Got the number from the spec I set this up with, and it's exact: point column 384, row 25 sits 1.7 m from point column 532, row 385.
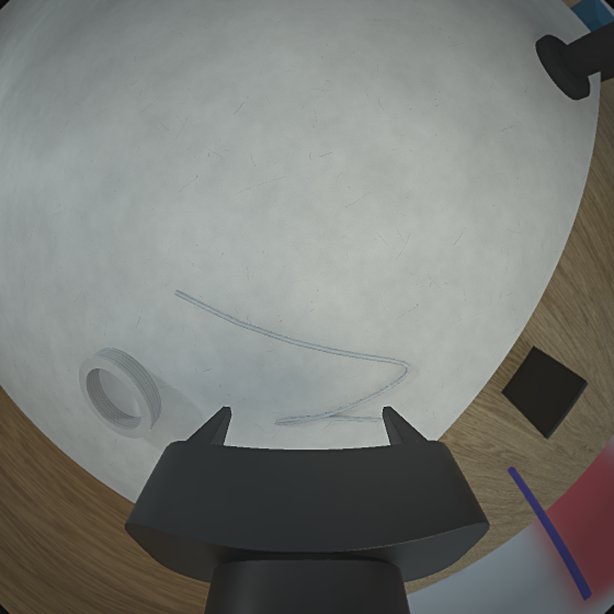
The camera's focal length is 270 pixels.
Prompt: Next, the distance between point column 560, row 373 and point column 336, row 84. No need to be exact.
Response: 1.64 m

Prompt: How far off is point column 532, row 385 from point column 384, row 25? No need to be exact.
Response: 1.7 m

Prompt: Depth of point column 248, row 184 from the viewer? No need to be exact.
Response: 0.2 m

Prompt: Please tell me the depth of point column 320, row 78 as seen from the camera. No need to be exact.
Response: 0.17 m

